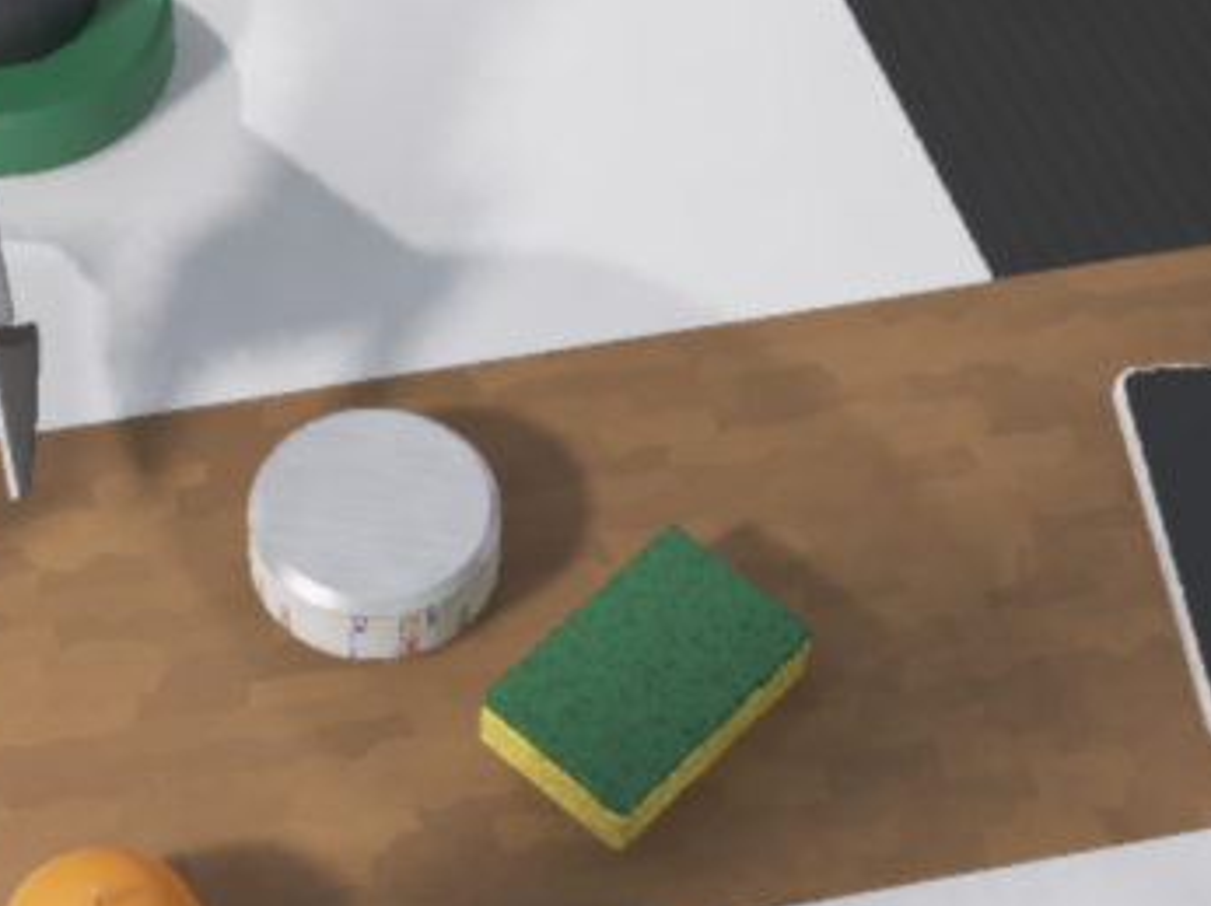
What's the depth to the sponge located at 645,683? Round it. 101 cm or so.
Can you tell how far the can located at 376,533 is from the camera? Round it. The camera is 104 cm from the can located at 376,533.
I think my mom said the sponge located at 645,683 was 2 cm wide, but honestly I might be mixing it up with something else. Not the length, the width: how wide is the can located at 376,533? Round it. About 8 cm across.
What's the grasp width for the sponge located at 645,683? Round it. It measures about 6 cm.
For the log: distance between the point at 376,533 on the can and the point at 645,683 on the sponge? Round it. 10 cm or so.
